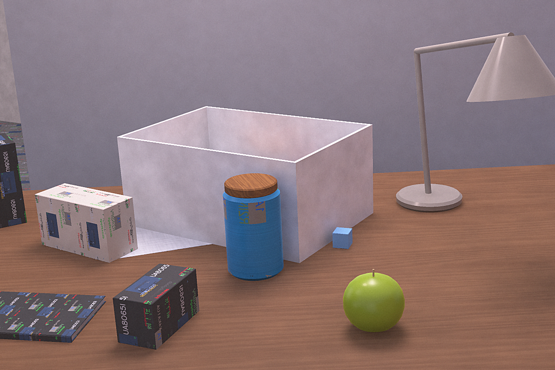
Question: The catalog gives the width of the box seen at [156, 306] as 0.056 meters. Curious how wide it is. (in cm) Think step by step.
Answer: Physical span = 5.6 cm (as stated)
Answer: 5.6 cm
